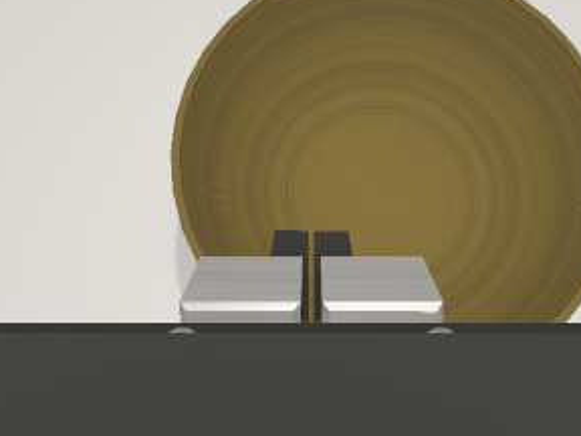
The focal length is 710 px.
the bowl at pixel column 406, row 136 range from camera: 31.2 centimetres
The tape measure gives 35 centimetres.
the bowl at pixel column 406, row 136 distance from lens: 35 centimetres
